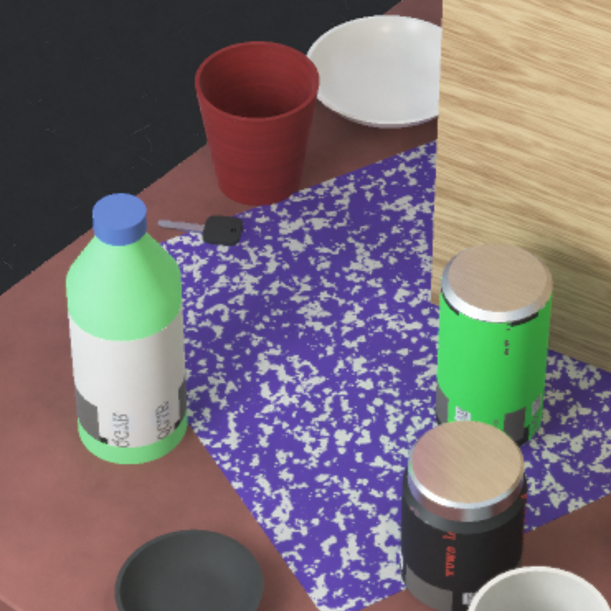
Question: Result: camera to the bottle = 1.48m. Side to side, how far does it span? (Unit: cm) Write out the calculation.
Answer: Depth ~ 148.0 cm (given)
Edge pixels: (70, 331), (182, 325)
Size in the image = sqrt((182 - 70)**2 + (331 - 325)**2) = 112 px
Focal length ~ 2550 px
Real size = depth * size in the image / focal length = 148.0 * 112 / 2550 = 6.5 cm
